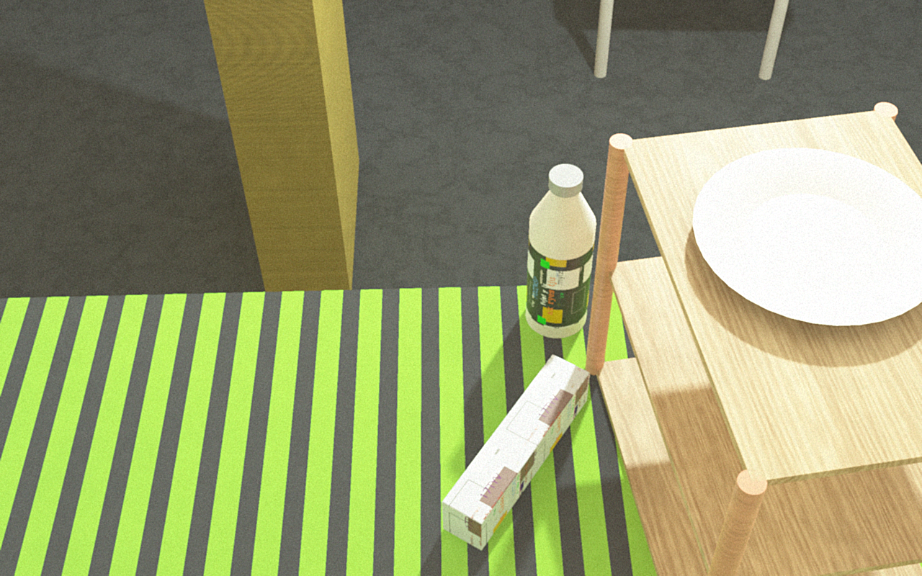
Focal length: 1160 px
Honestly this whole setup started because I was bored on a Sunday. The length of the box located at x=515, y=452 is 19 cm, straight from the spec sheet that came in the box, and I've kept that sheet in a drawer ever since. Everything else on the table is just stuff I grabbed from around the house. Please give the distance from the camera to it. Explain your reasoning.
Actual size = 19.0 cm (your figure)
Edge pixels: (455, 535), (575, 365)
Apparent size = √((575 - 455)² + (535 - 365)²) = 208 px
Distance from the camera = focal length × actual size / apparent size = 1160 × 19.0 / 208 = 106.0 cm
